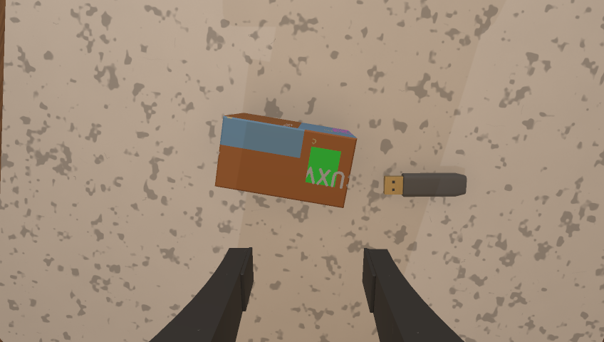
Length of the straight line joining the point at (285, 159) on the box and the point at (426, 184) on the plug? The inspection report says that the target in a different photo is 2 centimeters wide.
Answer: ~10.2 centimeters
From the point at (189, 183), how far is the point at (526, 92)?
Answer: ~22.9 centimeters
